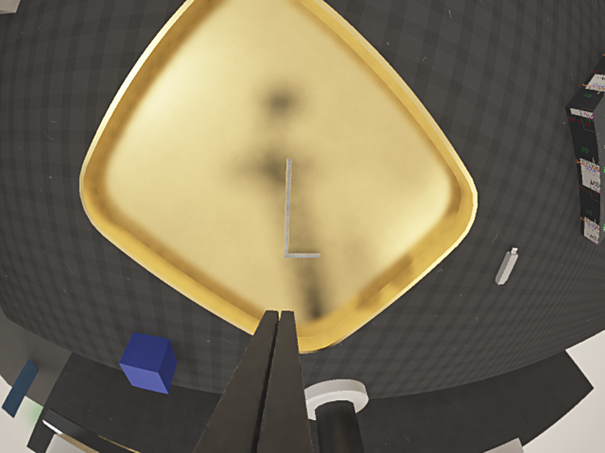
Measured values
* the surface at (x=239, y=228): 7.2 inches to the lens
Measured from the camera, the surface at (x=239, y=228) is 7.2 inches away.
